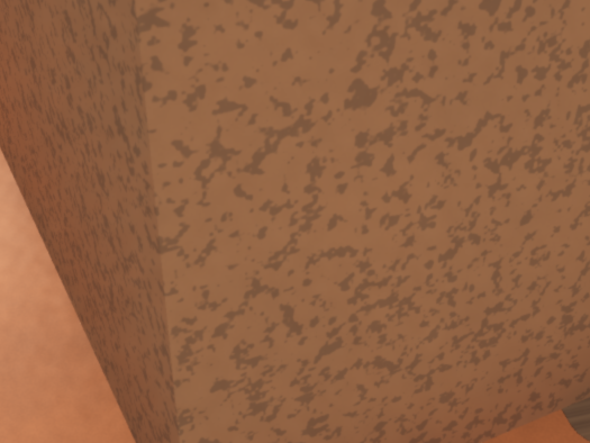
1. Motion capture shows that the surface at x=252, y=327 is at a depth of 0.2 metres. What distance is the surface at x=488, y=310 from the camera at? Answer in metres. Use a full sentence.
Along the camera's viewing axis, the surface at x=488, y=310 is 0.23 metres out.
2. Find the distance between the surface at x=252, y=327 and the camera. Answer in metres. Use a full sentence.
The distance from the camera to the surface at x=252, y=327 is 0.2 metres.
